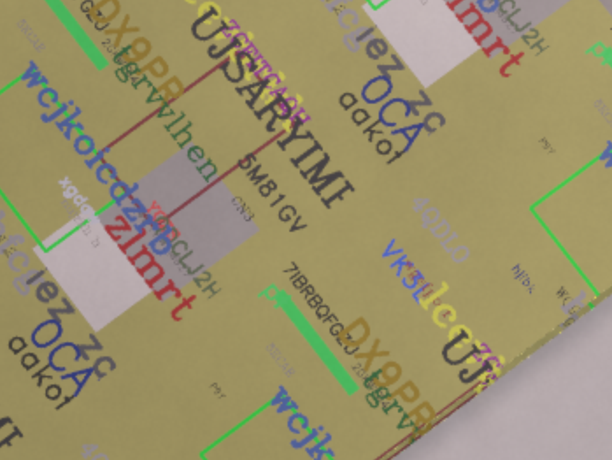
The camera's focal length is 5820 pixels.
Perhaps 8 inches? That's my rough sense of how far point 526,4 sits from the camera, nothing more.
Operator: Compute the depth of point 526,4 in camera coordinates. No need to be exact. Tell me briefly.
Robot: Around 39 inches.
